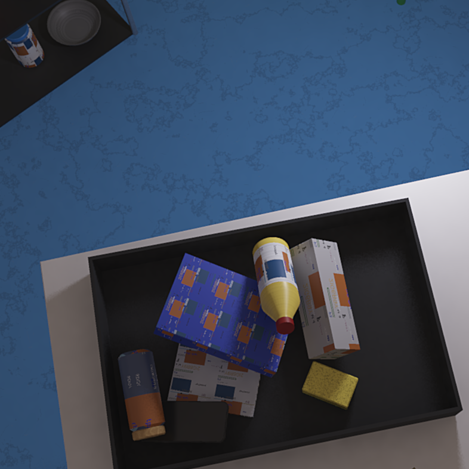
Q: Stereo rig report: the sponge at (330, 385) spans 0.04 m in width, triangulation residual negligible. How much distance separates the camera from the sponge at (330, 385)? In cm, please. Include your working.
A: Physical size ~ 4.0 cm (from the question)
Edge pixels: (323, 401), (336, 370)
Size in pixels = sqrt((336 - 323)**2 + (401 - 370)**2) = 34 px
Focal length ~ 830 px
Depth = focal length * physical size / size in pixels = 830 * 4.0 / 34 = 97.6 cm
